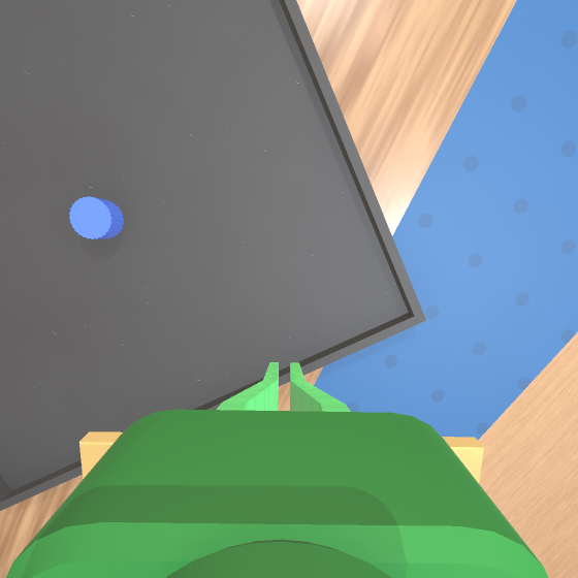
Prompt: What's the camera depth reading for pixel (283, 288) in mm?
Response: About 173 mm.

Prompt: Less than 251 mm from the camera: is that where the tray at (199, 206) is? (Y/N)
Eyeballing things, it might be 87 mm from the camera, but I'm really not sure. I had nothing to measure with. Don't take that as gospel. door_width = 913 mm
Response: Y.

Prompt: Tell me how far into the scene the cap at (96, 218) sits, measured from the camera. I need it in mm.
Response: About 153 mm.

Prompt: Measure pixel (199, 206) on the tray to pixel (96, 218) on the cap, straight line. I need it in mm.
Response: About 50 mm.

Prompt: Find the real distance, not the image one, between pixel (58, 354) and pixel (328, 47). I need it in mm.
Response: About 221 mm.

